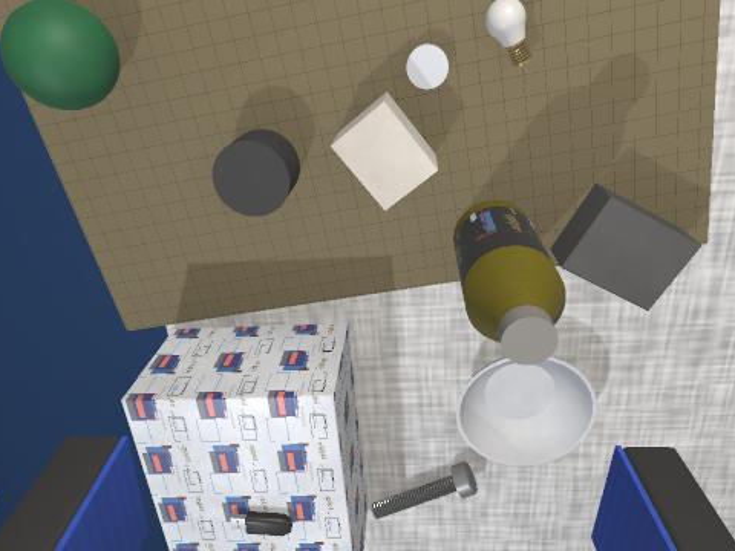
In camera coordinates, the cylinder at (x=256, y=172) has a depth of 384 mm.
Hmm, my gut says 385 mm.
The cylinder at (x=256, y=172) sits 384 mm from the camera.
